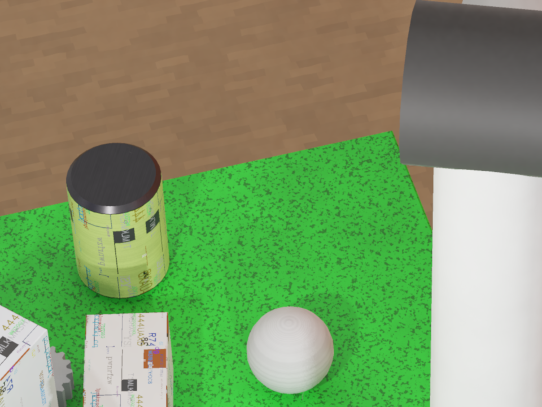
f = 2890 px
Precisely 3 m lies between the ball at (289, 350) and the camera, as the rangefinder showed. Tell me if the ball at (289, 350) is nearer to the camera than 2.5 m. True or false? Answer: False.
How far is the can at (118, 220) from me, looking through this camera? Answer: 3.06 m.
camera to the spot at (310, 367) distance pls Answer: 3.01 m.
